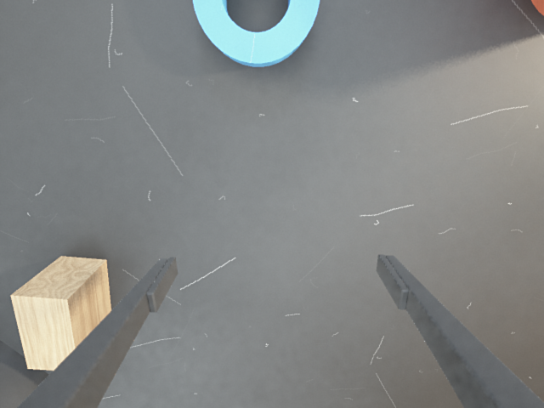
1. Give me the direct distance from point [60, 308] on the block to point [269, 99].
16.6 centimetres
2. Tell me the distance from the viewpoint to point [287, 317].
22 centimetres
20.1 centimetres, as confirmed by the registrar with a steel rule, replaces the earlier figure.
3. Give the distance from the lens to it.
20.1 centimetres
